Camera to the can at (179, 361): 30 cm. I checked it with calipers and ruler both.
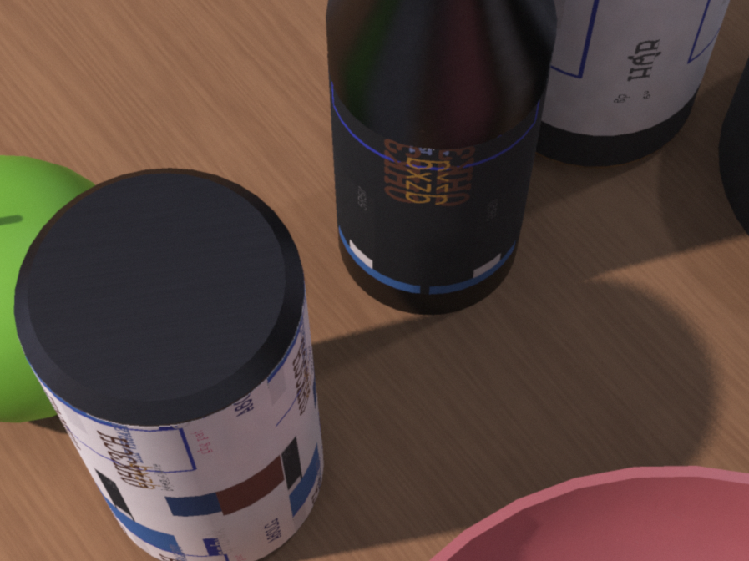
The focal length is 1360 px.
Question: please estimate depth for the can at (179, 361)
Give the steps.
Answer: Depth = 30.0 cm (from the question)
There's nothing to calculate: the depth is 30.0 cm.
